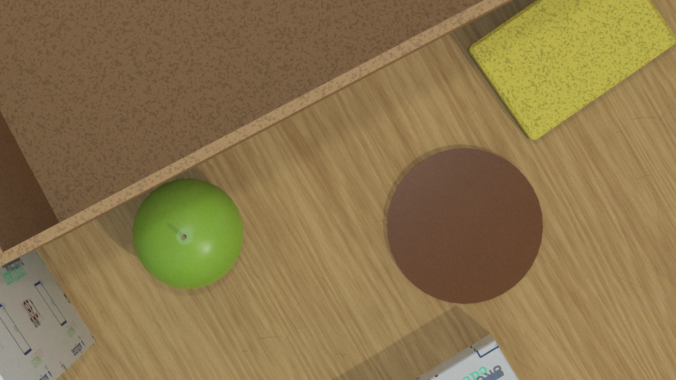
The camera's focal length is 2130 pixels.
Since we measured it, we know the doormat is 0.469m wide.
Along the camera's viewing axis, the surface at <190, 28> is 1.238m out.
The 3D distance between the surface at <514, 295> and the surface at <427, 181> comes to 0.084m.
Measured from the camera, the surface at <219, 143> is 1.024m away.
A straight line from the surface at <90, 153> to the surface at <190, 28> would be 0.094m long.
